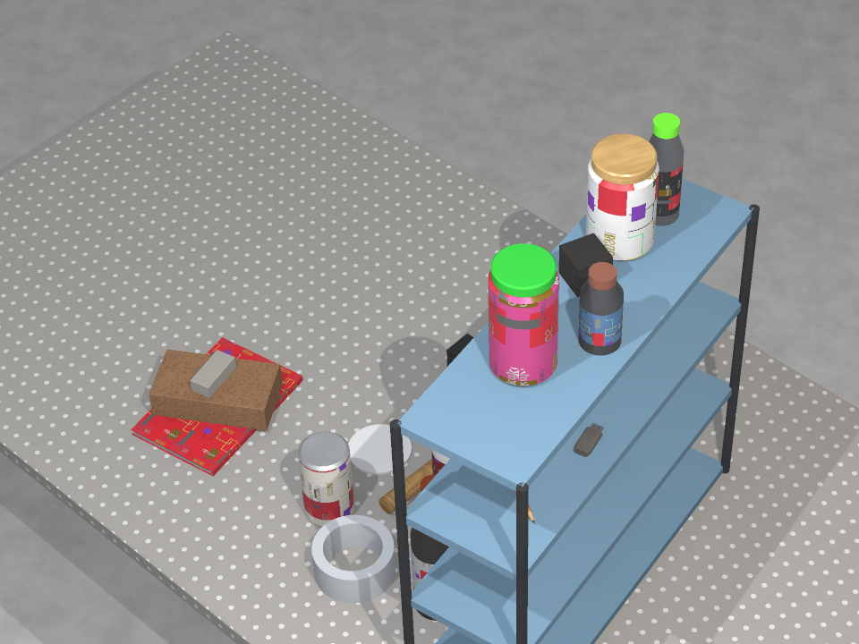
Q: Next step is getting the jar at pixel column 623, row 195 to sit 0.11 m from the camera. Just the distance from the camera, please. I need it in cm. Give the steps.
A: True span ≈ 14.4 cm
Opposite edges: (620, 260), (624, 134)
Span in pixels = sqrt((624 - 620)^2 + (260 - 134)^2) = 126 px
Focal length ≈ 2080 px
Distance = focal length * true span / span in pixels = 2080 * 14.4 / 126 = 237.7 cm
